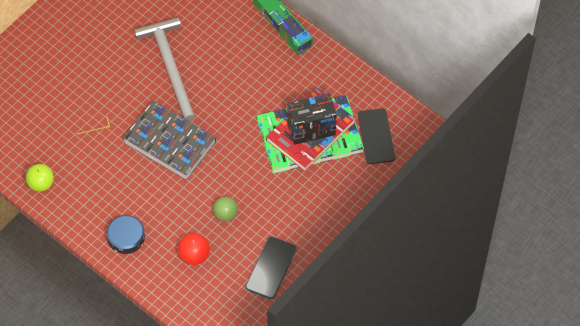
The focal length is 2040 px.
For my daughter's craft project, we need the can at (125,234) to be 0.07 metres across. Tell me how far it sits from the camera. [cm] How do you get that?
Physical size ≈ 8.4 cm
Endpoints: (107, 237), (144, 231)
Apparent size = √((144 − 107)² + (237 − 231)²) = 37 px
Distance from the camera = focal length × physical size / apparent size = 2040 × 8.4 / 37 = 463.1 cm
